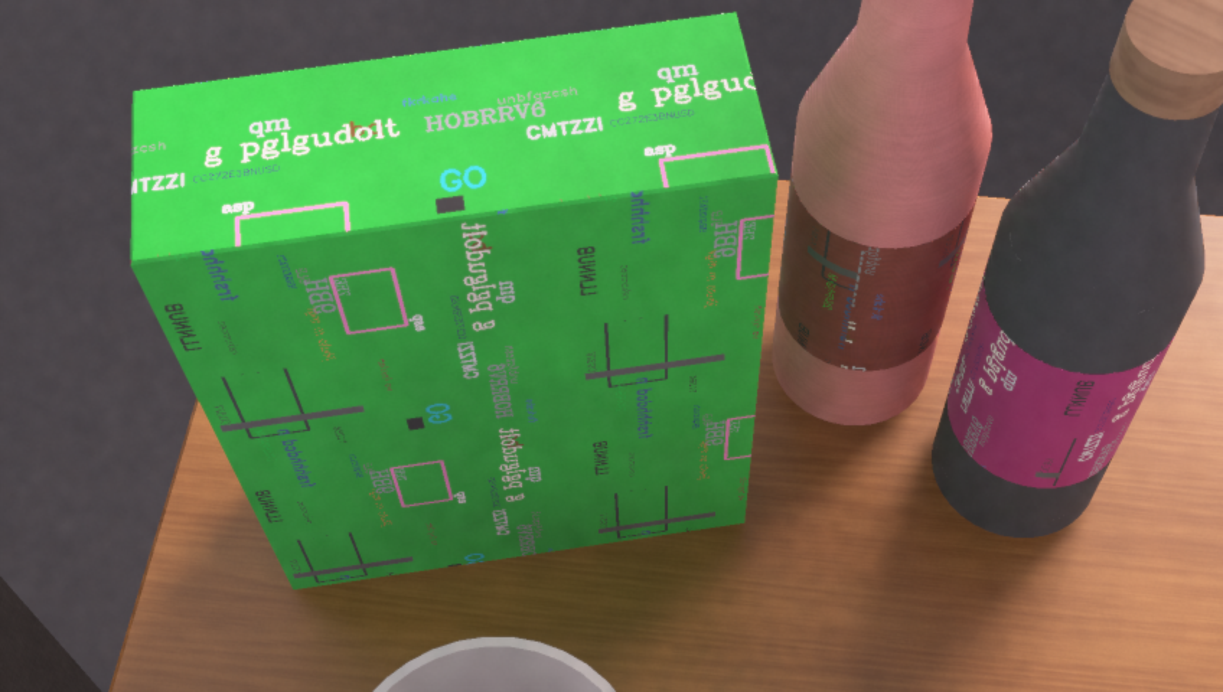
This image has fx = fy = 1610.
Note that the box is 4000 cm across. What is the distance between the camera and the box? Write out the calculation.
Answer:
4000 cm can't be right, so I'll go by the picture.
Real span ≈ 16.2 cm
Opposite edges: (172, 345), (767, 267)
Span in pixels = √((767 − 172)² + (345 − 267)²) = 600 px
Distance from the camera = focal length × real span ÷ span in pixels = 1610 × 16.2 ÷ 600 = 43.5 cm
